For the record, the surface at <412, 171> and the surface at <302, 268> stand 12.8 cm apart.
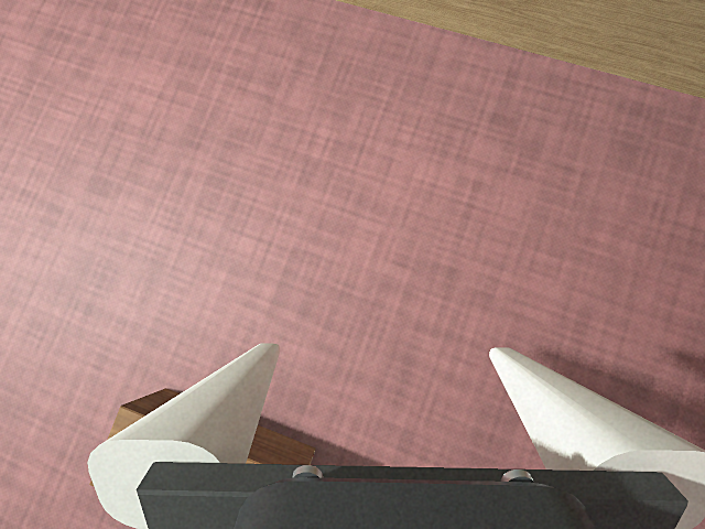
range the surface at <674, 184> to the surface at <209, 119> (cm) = 40.6
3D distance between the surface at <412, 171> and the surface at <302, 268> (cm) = 12.8
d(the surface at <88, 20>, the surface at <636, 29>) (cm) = 167.7
